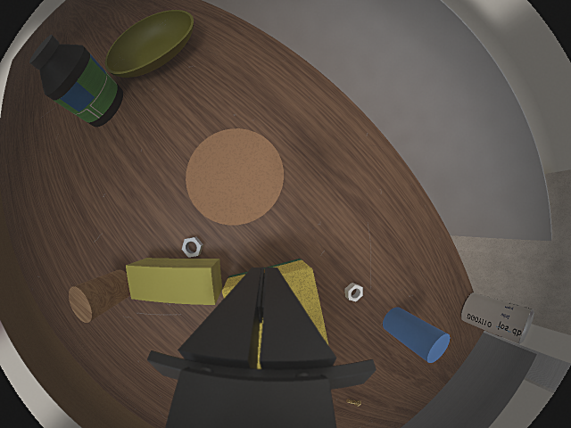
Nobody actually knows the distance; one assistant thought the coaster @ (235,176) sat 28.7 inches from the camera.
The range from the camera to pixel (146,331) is 6 inches.
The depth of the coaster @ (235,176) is 6.7 inches.
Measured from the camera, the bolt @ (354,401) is 7.1 inches away.
